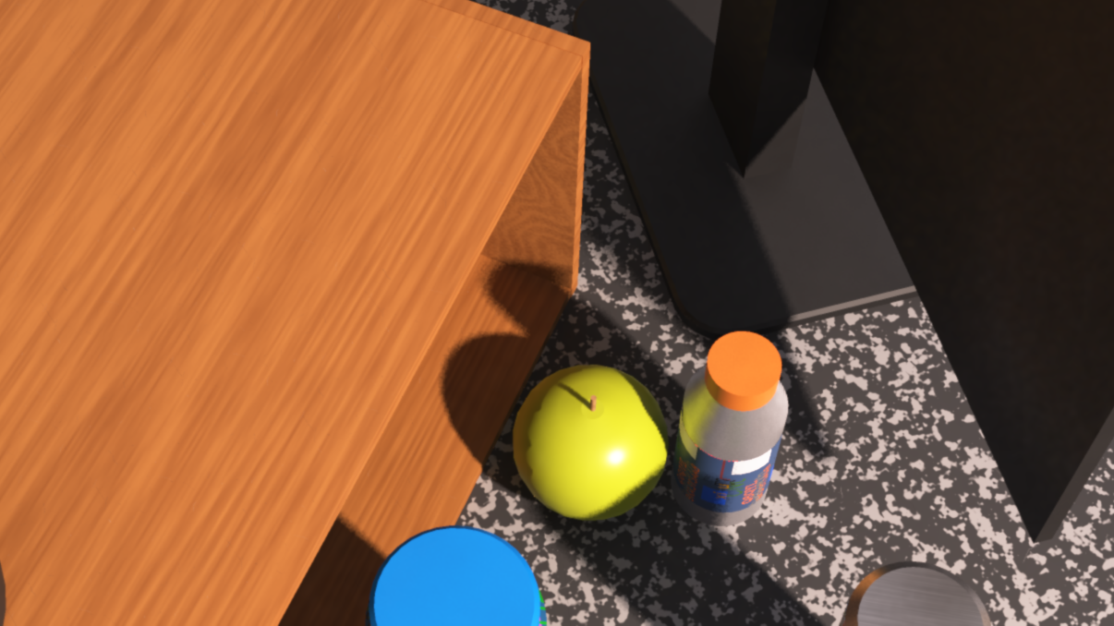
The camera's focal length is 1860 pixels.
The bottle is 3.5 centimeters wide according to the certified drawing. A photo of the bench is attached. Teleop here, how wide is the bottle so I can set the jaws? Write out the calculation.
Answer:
Actual size = 3.5 cm (your figure)
So the width is 3.5 cm.
